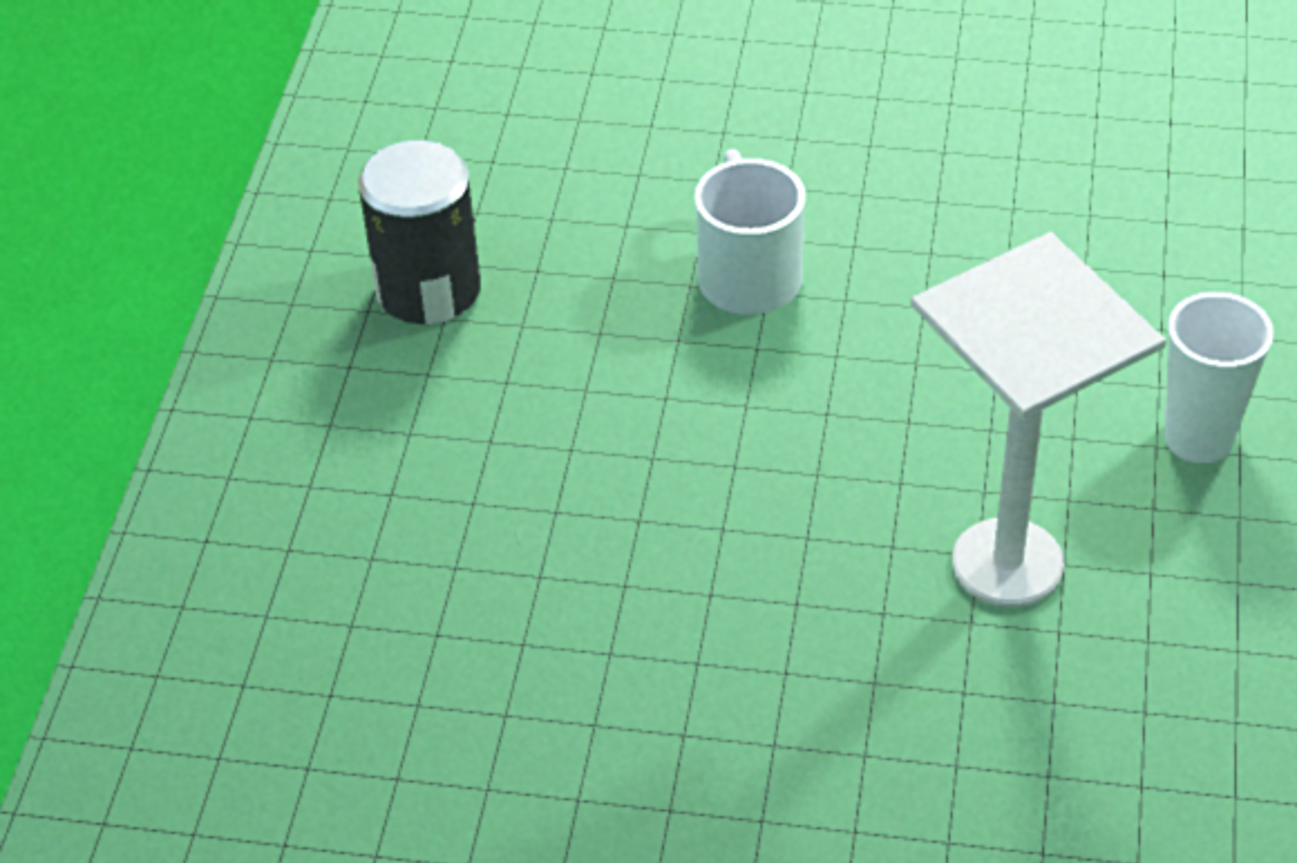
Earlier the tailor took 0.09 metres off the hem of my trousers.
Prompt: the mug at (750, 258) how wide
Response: Approximately 0.07 metres

